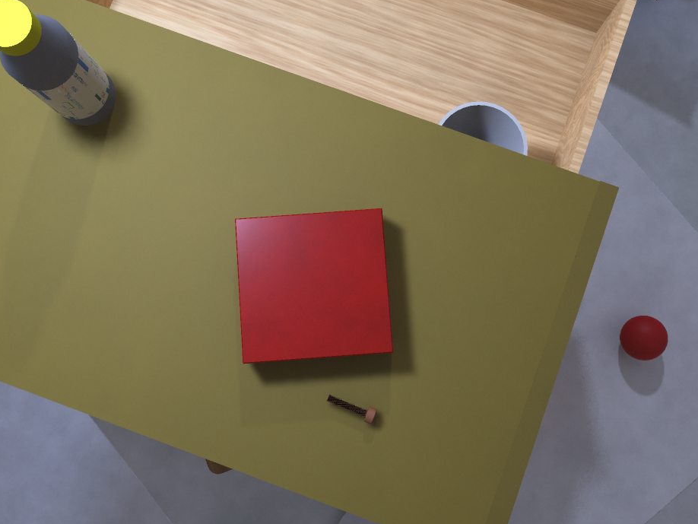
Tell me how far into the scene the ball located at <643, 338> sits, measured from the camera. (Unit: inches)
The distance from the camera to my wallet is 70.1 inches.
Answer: 34.3
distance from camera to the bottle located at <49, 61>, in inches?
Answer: 17.8
